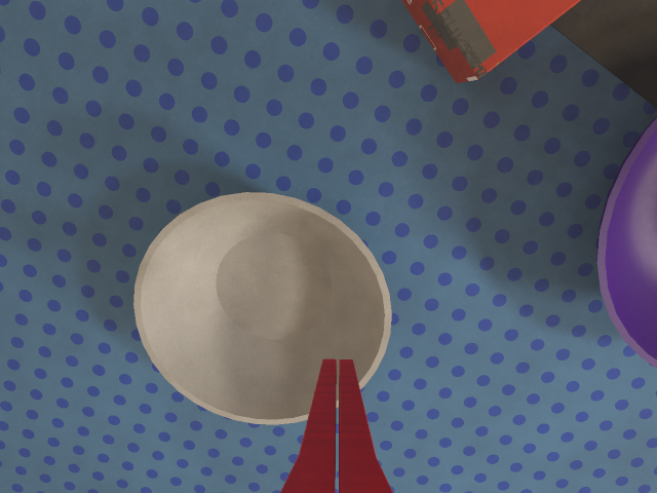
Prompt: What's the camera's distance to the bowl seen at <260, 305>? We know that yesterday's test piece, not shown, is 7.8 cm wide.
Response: 22.1 cm

